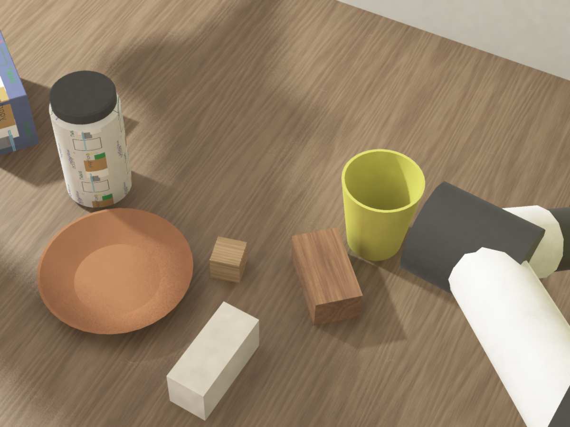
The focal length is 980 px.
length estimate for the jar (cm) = 15.5
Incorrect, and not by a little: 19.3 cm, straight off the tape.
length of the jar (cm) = 19.3
